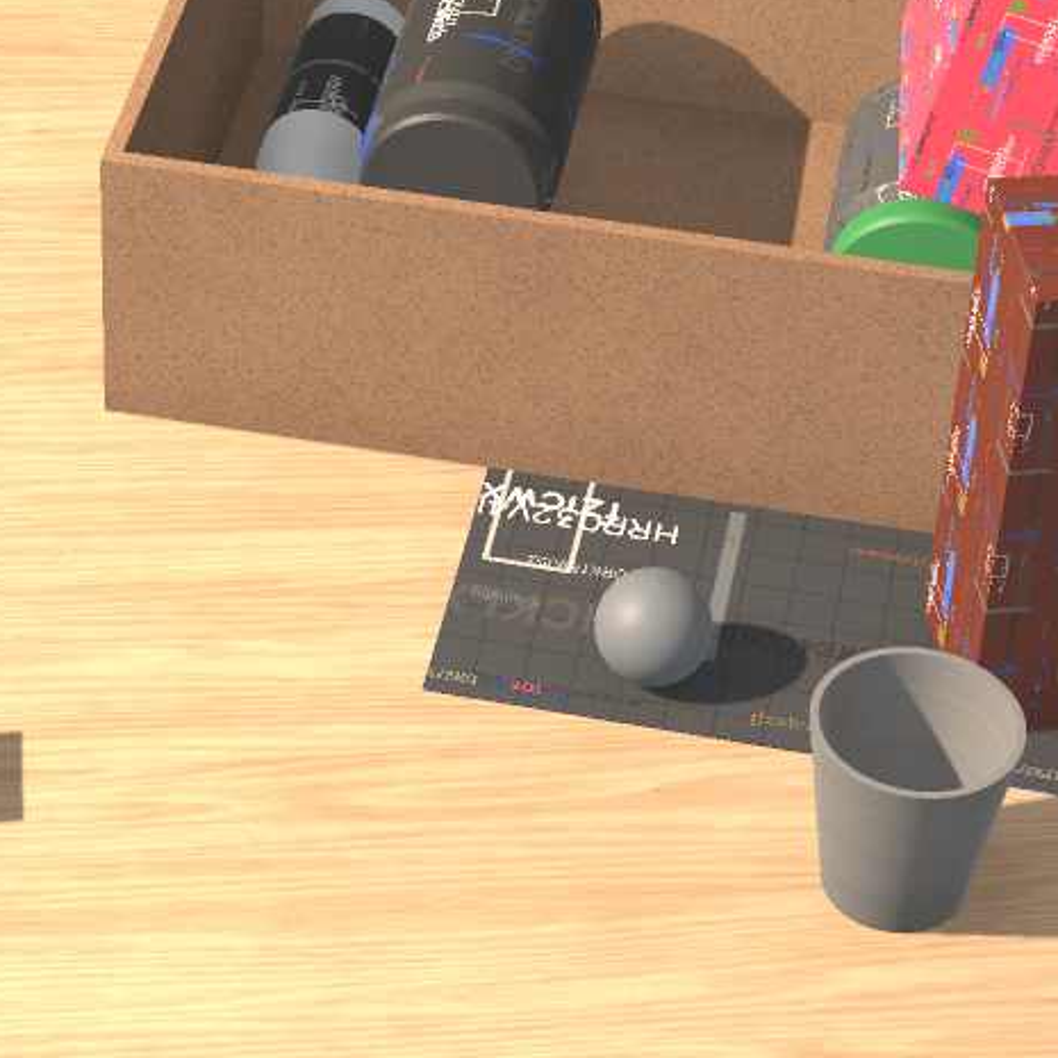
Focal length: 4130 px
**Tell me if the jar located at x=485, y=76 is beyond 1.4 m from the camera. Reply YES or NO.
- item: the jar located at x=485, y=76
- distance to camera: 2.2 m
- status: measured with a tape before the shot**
YES

